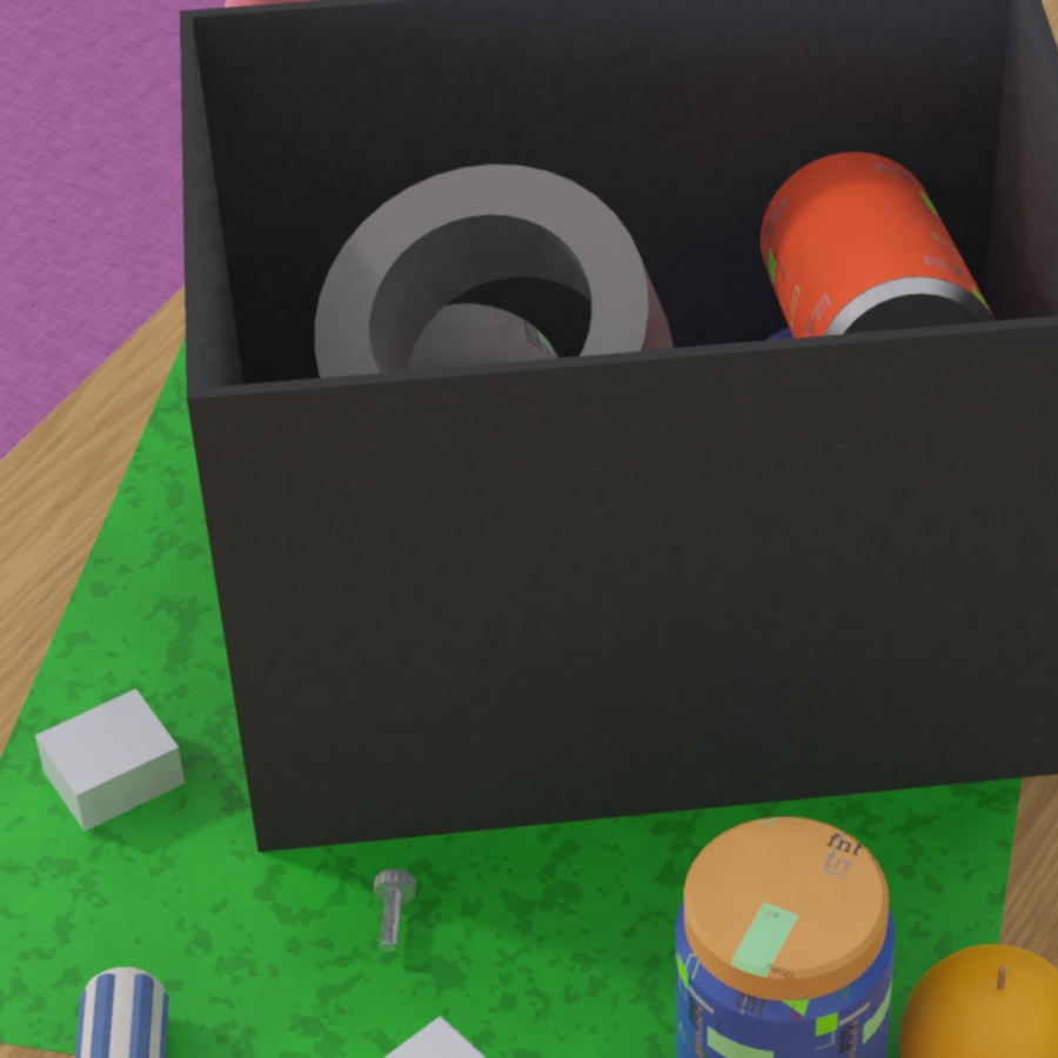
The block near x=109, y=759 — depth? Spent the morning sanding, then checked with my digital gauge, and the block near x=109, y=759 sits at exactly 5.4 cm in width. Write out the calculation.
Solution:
True span ≈ 5.4 cm (given)
Opposite edges: (54, 786), (166, 732)
Apparent span = √((166 − 54)² + (786 − 732)²) = 124 px
Focal length ≈ 3160 px
Depth = focal length × true span ÷ apparent span = 3160 × 5.4 ÷ 124 = 137.6 cm
